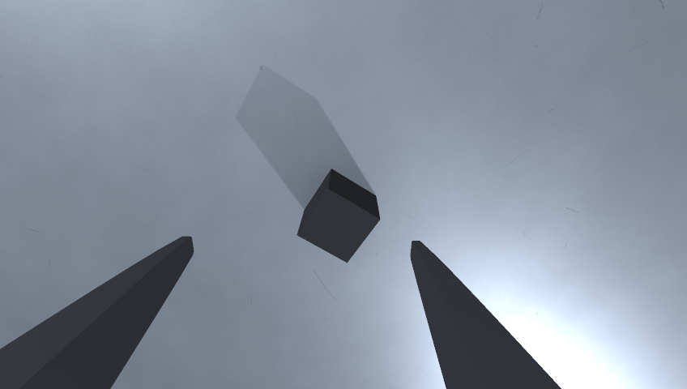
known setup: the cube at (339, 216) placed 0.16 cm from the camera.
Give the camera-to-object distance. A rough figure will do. 0.16 cm can't be right. It looks like about 0.16 metres.
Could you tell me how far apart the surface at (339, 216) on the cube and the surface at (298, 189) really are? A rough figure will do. Close to 0.04 metres.
